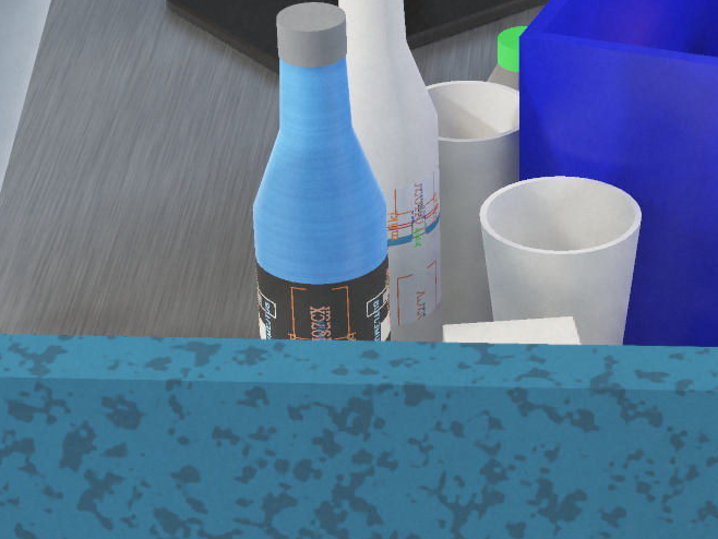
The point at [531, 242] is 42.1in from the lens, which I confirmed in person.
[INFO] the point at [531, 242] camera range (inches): 42.1
